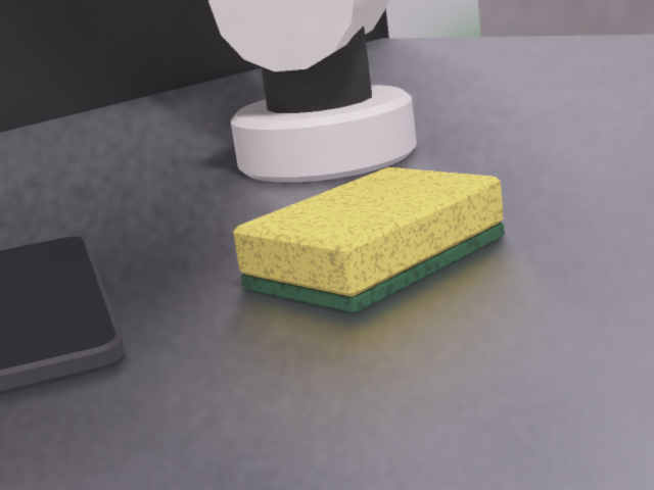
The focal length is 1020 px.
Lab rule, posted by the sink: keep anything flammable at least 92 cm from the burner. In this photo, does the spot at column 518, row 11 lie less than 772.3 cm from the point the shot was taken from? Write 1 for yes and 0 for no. 1
